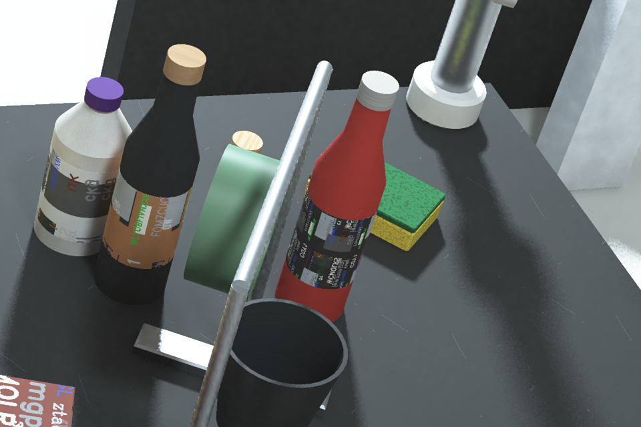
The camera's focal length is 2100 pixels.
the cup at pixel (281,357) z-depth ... 143 cm
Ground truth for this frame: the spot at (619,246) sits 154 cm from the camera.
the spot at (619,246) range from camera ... 154 cm
